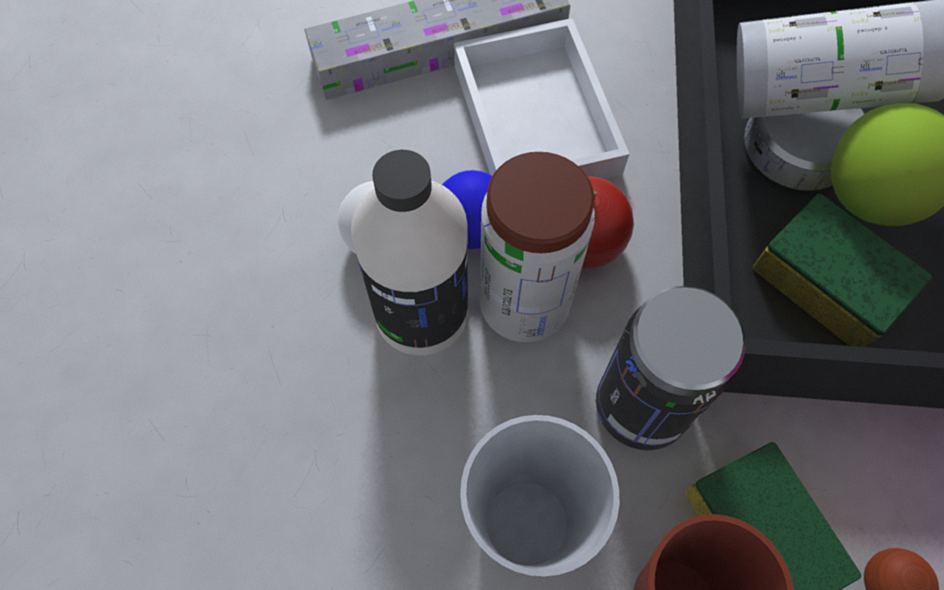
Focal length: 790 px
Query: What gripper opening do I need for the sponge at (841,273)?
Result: 9.3 centimetres
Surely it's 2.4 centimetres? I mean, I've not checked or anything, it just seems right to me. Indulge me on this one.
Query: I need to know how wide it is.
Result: 9.3 centimetres
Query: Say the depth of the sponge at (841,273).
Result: 53.4 centimetres
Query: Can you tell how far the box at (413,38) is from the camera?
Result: 62.7 centimetres
